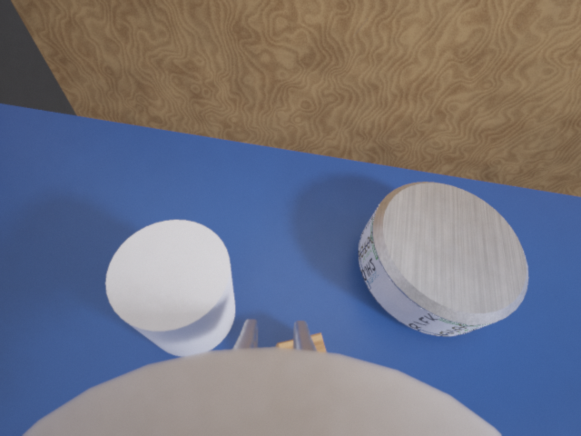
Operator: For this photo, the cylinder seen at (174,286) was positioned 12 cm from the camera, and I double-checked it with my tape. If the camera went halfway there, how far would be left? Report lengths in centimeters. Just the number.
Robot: 6
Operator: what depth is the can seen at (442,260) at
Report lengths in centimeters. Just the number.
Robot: 17
